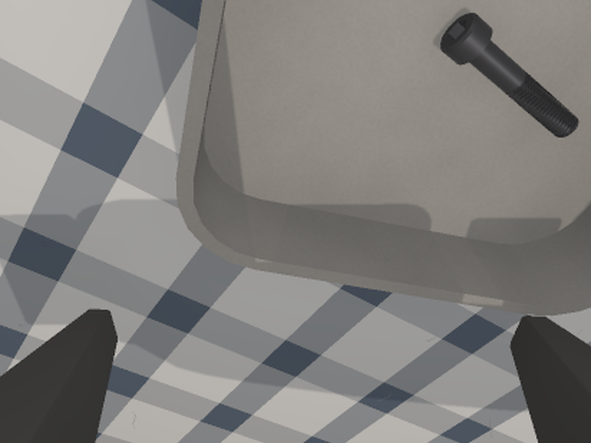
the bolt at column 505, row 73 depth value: 106 mm
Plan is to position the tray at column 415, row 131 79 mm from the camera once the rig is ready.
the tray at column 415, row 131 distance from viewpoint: 122 mm
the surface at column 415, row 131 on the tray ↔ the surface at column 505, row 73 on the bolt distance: 24 mm
